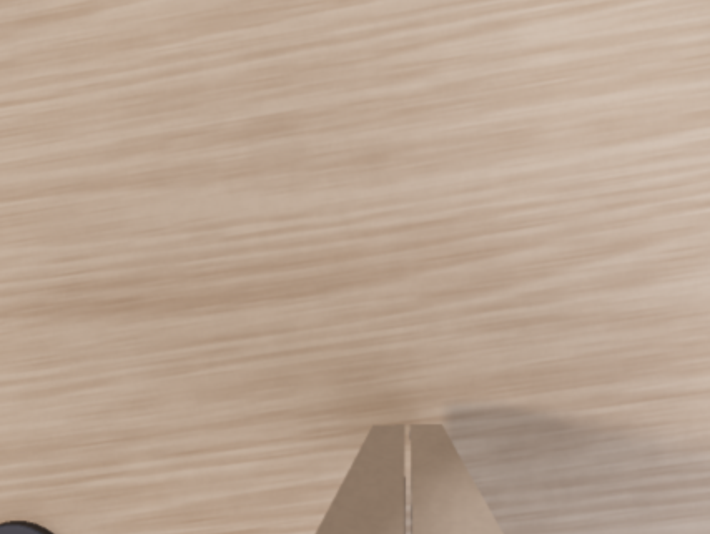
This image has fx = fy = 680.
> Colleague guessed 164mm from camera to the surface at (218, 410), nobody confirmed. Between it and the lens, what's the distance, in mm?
About 119mm from the camera.
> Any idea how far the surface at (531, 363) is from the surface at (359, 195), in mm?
Estimated: 39mm.
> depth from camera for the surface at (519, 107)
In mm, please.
It's roughly 108mm from the lens.
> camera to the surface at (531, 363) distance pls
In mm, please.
That's 111mm.
